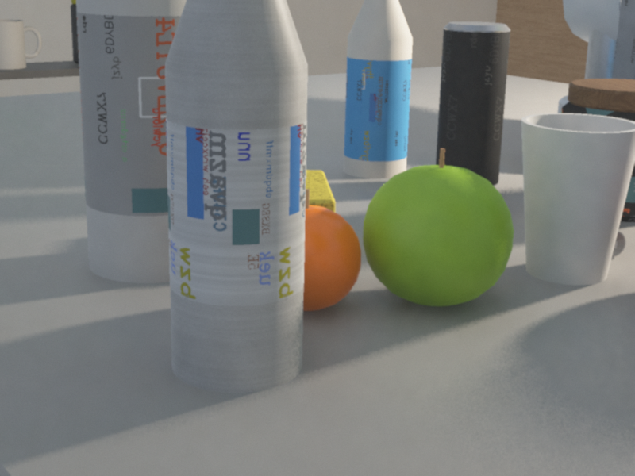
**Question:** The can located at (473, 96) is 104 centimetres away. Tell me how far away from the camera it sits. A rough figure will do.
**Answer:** It's 104 centimetres, as stated.

